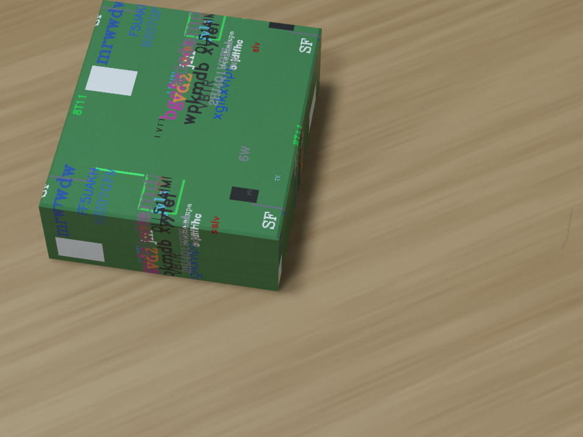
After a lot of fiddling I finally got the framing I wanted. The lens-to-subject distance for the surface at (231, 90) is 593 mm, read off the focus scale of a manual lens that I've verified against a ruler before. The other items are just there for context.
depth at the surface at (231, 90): 593 mm
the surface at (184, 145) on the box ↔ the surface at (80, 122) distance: 40 mm
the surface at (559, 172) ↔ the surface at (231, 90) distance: 131 mm
